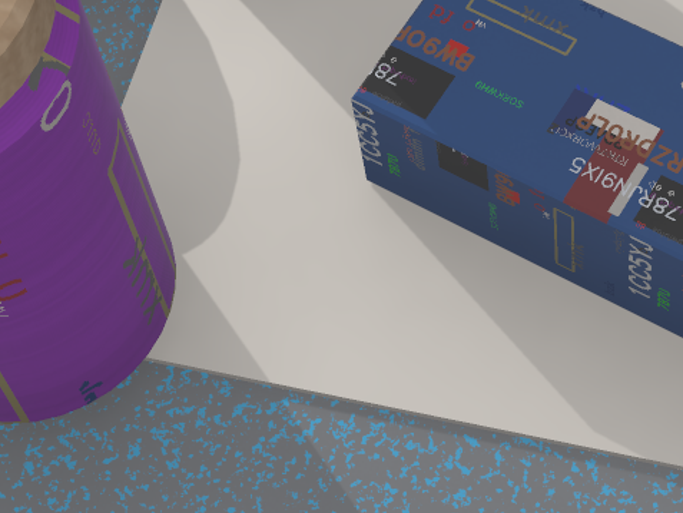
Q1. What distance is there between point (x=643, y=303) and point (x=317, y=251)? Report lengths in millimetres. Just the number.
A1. 74

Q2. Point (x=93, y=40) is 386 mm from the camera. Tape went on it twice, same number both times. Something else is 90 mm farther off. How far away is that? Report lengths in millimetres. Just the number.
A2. 476

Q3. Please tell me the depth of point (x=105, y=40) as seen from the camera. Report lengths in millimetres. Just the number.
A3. 496

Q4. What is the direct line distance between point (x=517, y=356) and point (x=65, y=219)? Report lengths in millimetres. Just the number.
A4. 108

